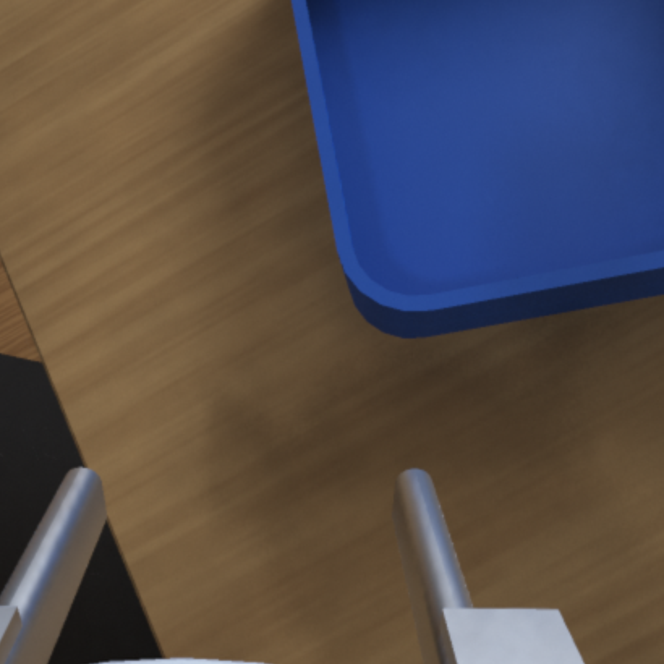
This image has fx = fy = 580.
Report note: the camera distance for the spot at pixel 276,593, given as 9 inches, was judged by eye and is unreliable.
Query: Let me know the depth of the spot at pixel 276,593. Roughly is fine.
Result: around 7 inches
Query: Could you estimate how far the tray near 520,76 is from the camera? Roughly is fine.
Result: around 8 inches
